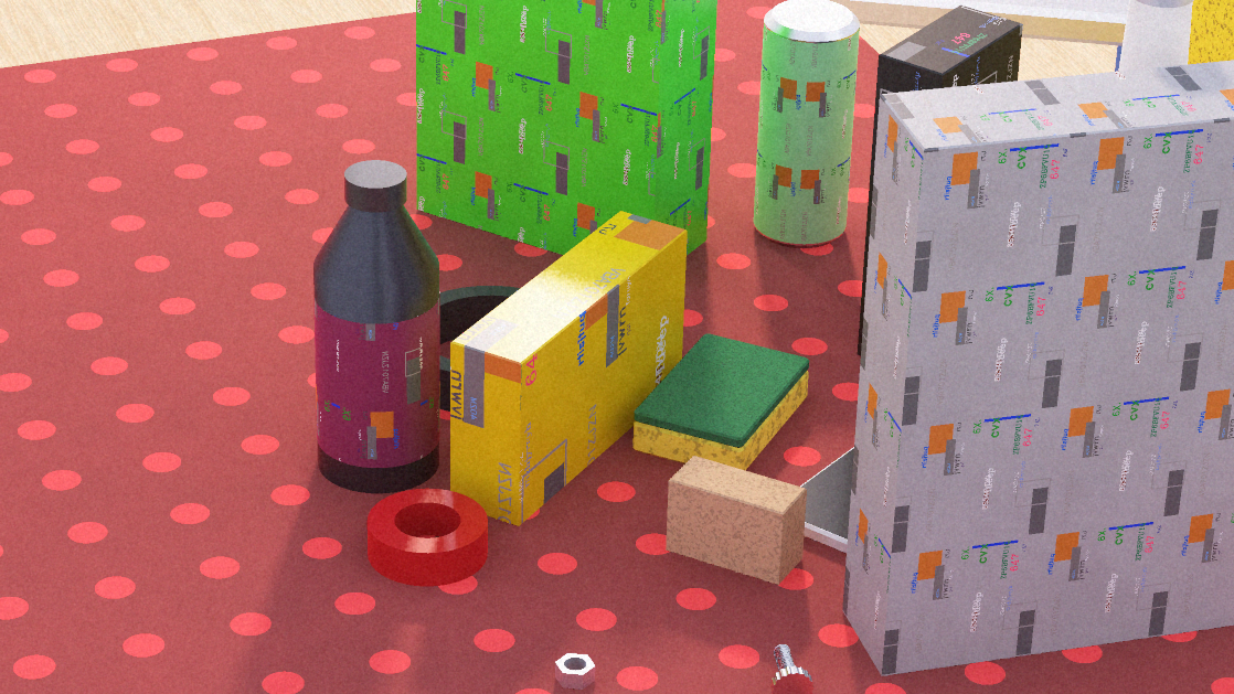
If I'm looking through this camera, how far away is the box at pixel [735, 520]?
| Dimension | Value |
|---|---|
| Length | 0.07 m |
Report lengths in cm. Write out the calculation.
True size ~ 7.0 cm (given)
Endpoints: (668, 499), (802, 539)
Size in the image = sqrt((802 - 668)**2 + (539 - 499)**2) = 140 px
Focal length ~ 3450 px
Depth = focal length * true size / size in the image = 3450 * 7.0 / 140 = 172.5 cm
